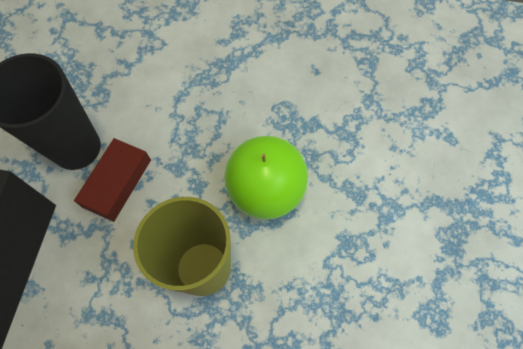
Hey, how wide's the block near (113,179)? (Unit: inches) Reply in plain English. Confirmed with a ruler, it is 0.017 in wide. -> That 0.017 in doesn't fit this picture. I'd estimate 1.5 in.
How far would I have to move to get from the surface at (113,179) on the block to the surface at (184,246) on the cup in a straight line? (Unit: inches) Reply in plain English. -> It comes to 3.6 in.
